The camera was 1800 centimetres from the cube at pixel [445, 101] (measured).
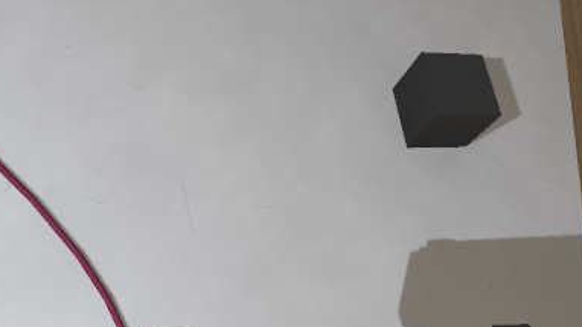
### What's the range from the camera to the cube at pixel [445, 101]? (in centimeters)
That 1800 centimetres doesn't fit this picture. I'd estimate 40.4 centimetres.

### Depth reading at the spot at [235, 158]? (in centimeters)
40 centimetres

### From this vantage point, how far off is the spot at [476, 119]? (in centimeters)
41.2 centimetres

